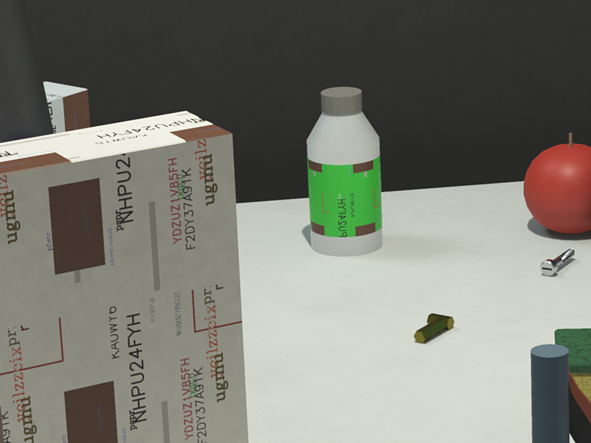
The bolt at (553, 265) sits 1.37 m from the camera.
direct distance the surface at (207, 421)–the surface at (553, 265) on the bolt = 0.32 m.
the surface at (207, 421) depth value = 1.11 m.
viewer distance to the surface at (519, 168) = 1.65 m.
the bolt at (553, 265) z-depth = 1.37 m.
